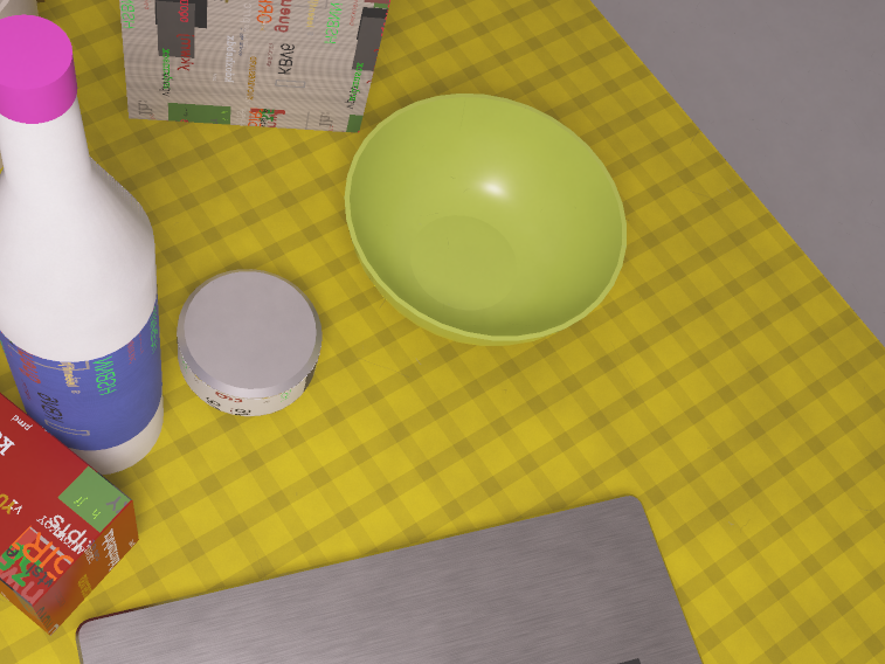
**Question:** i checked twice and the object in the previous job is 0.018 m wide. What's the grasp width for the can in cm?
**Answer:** 8.3 cm

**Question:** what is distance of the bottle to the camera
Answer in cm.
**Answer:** 40.7 cm

